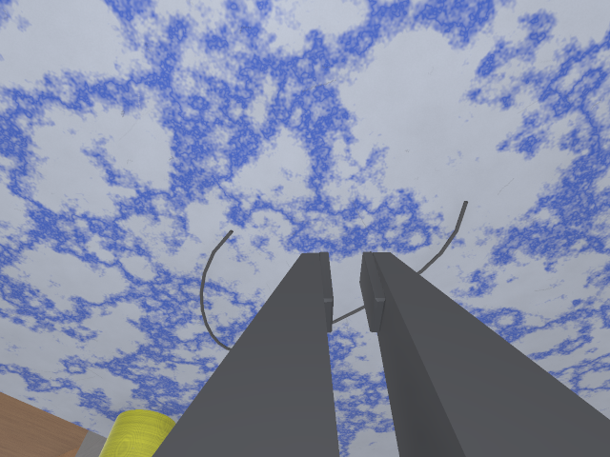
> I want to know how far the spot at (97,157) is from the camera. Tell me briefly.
Depth: 0.225 metres.
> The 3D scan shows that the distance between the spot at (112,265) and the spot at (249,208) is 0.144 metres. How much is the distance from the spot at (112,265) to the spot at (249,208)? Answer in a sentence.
I get 0.144 metres.
